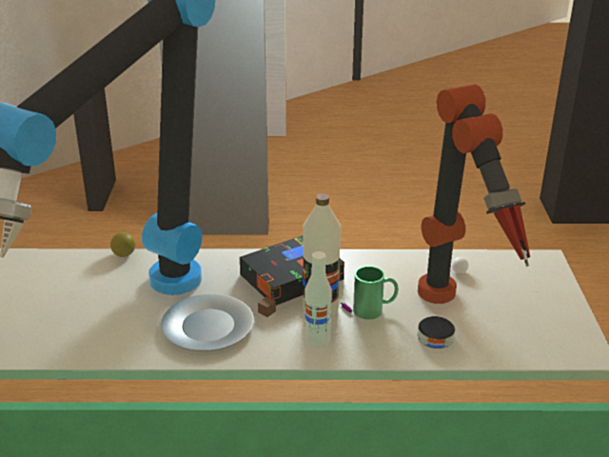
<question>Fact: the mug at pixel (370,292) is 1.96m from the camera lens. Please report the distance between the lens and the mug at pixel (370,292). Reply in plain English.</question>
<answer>Based on your figure, 1.96m.</answer>
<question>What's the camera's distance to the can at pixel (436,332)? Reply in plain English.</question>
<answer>Depth: 1.9m.</answer>
